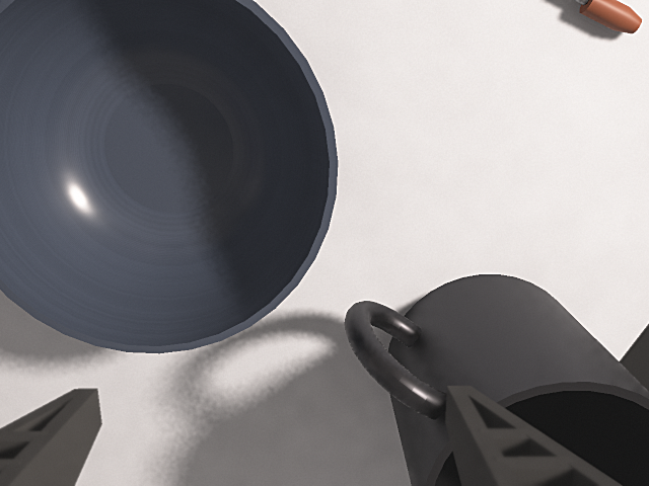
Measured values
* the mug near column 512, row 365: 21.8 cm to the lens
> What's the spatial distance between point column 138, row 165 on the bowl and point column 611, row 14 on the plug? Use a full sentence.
The distance from point column 138, row 165 on the bowl to point column 611, row 14 on the plug is 20.1 cm.
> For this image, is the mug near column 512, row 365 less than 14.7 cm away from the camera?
No.
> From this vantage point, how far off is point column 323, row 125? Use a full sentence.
The camera sees point column 323, row 125 at a depth of 22.4 cm.
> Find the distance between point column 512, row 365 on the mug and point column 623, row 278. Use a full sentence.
Between point column 512, row 365 on the mug and point column 623, row 278, the distance is 11.4 cm.
